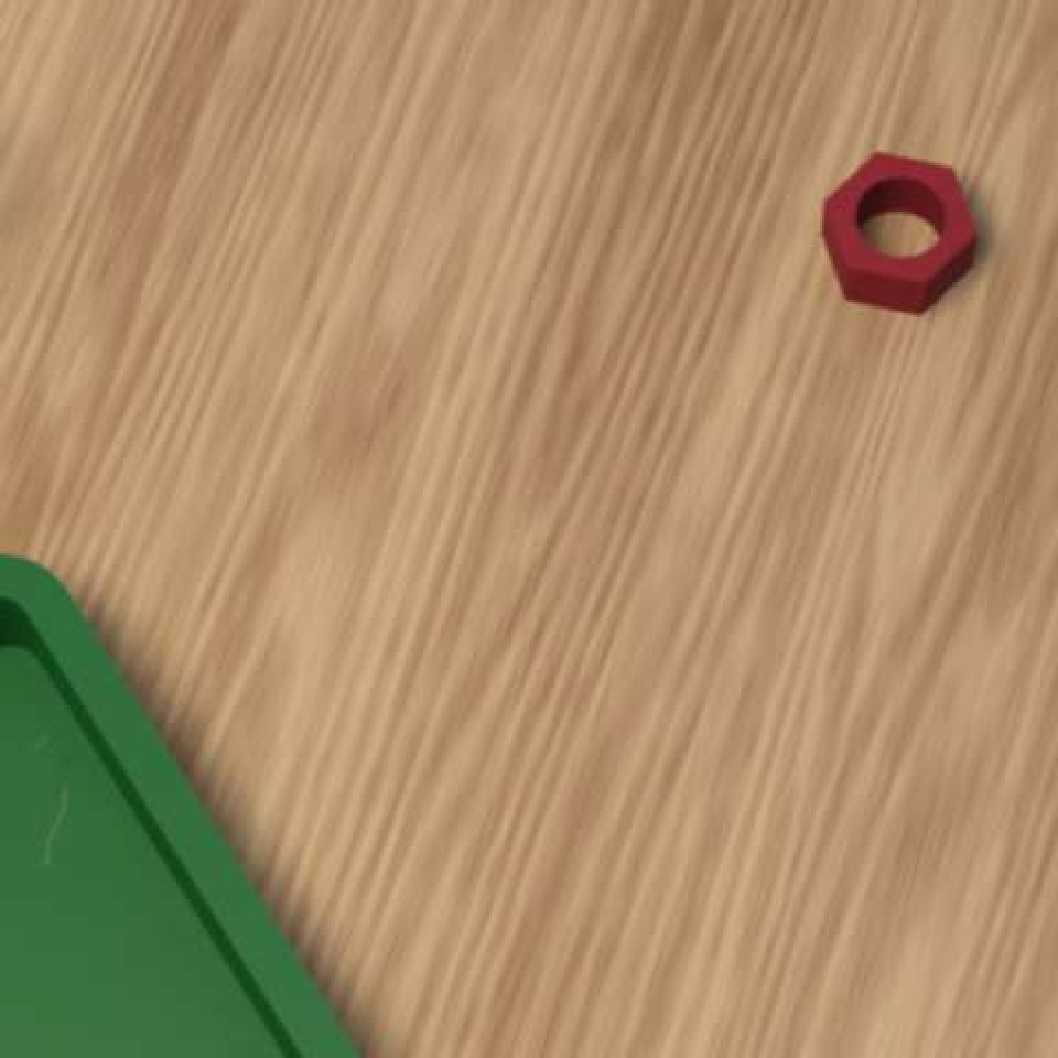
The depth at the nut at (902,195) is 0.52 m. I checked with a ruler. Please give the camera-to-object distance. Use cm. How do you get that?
Depth = 52.0 cm (from the question)
Answer: 52.0 cm
